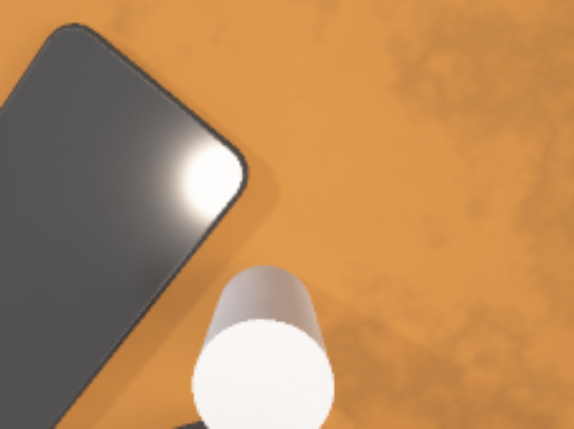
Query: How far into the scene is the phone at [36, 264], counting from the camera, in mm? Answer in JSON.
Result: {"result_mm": 191}
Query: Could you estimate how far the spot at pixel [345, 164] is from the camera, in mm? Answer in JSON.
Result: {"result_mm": 200}
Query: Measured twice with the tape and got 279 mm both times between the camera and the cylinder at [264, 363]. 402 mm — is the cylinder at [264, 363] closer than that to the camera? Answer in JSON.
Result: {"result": true}
